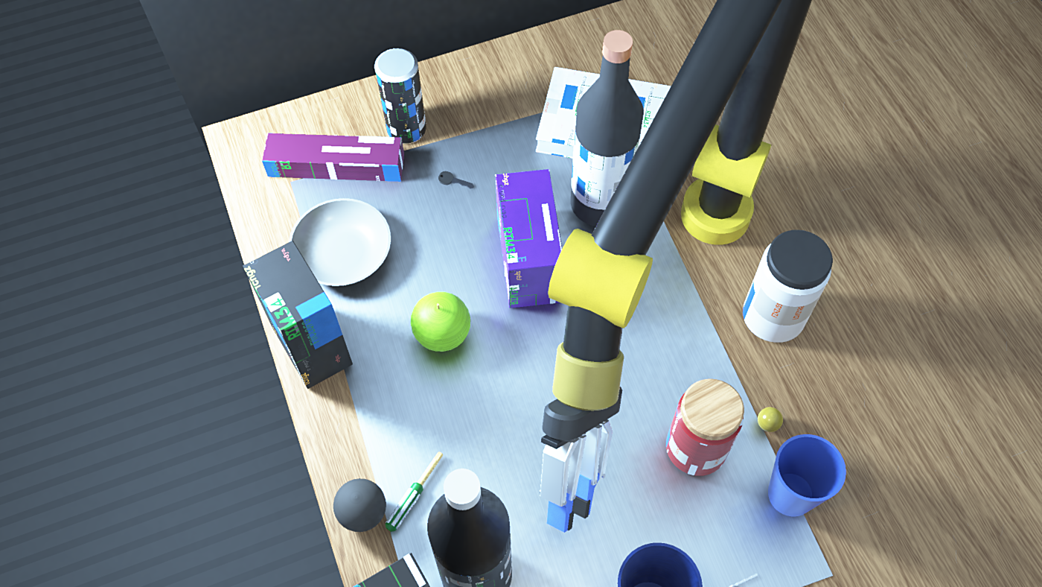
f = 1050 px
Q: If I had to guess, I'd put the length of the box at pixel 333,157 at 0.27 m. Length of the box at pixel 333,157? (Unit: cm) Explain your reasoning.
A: Depth ≈ 134.2 cm
Edge pixels: (263, 154), (403, 159)
Apparent size = √((403 - 263)² + (159 - 154)²) = 140 px
Actual size = depth · apparent size / focal length = 134.2 · 140 / 1050 = 17.9 cm
